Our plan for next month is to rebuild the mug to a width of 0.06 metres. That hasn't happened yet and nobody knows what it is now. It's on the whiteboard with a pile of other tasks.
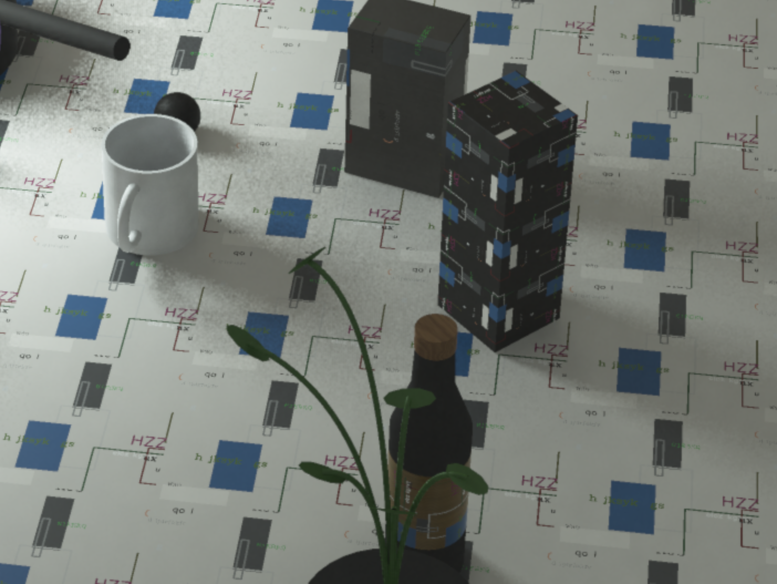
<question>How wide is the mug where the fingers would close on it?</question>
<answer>Roughly 0.08 metres.</answer>
